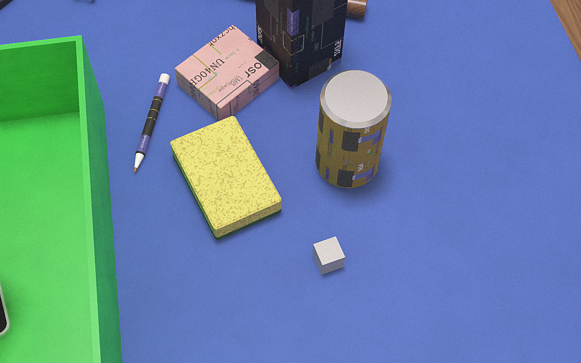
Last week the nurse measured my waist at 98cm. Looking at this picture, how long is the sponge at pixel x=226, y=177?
Roughly 11.5cm.
